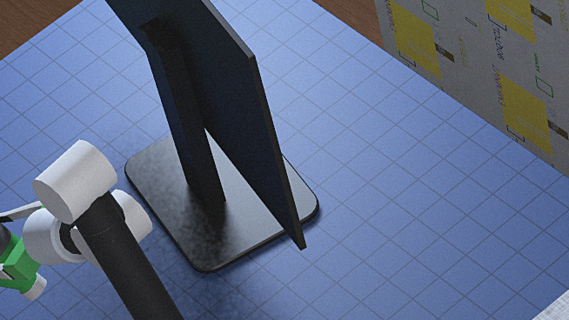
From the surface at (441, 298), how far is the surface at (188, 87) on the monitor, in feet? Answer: 1.2
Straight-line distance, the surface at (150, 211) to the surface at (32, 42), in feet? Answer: 1.2
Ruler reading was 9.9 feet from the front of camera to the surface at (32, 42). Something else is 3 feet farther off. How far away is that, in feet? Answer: 12.9
